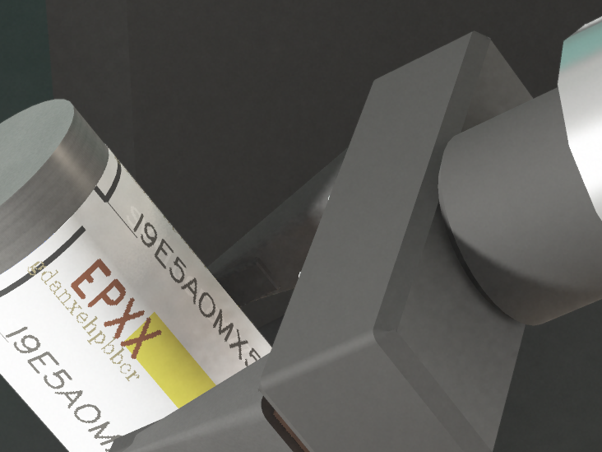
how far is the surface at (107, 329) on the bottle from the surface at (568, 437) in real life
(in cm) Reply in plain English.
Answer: I get 178.8 cm.
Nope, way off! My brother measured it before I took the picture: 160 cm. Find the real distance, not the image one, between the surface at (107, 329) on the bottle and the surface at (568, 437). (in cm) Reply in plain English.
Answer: You said it's 160 cm.
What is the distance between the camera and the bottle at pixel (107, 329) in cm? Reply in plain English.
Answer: That's 59 cm.
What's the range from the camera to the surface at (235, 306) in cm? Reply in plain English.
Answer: 62 cm.
